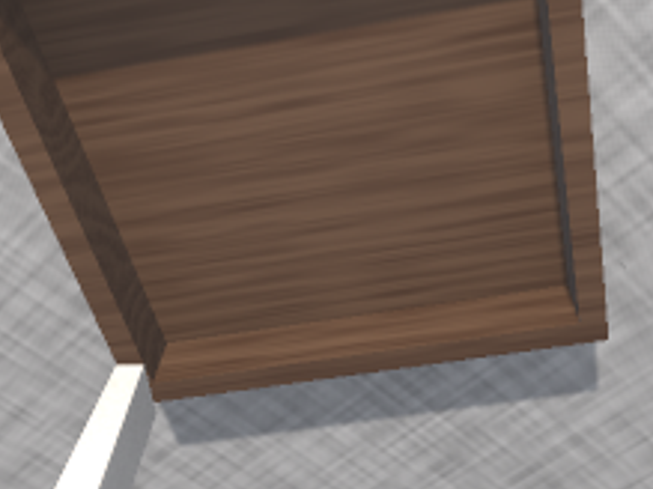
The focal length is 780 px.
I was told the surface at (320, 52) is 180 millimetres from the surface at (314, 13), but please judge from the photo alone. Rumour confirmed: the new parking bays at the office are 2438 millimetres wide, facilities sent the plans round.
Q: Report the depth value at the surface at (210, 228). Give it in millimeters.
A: 217 millimetres
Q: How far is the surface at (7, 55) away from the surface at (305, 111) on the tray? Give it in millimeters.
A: 68 millimetres
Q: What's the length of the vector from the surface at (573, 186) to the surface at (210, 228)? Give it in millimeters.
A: 97 millimetres
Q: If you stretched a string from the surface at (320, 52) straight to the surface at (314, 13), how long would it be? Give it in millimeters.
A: 10 millimetres
